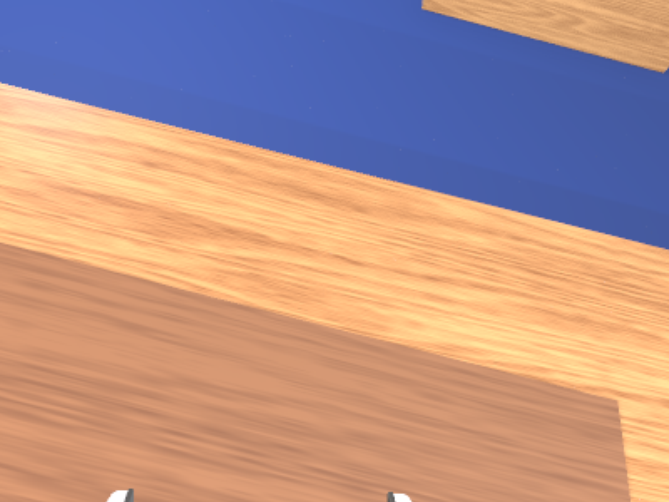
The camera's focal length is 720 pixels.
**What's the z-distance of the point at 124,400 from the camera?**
467 millimetres

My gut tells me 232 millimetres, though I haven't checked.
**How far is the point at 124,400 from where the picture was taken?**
467 millimetres

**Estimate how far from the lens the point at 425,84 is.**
1751 millimetres

